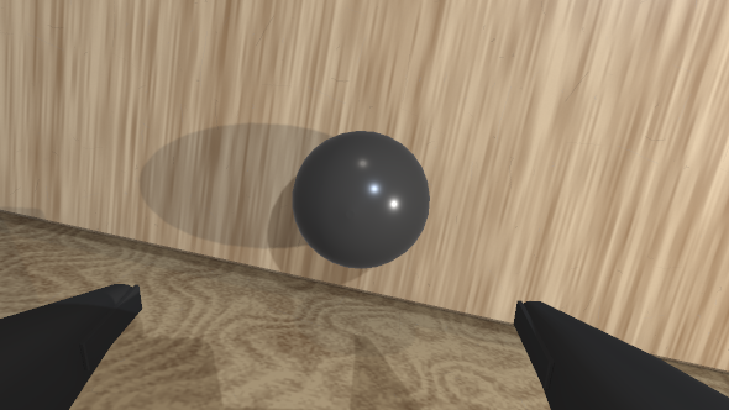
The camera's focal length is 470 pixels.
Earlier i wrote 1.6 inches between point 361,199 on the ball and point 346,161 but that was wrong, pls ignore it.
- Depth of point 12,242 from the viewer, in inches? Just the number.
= 10.8
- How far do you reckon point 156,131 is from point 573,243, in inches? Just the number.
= 8.9
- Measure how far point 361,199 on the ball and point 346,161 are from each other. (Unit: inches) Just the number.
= 0.7
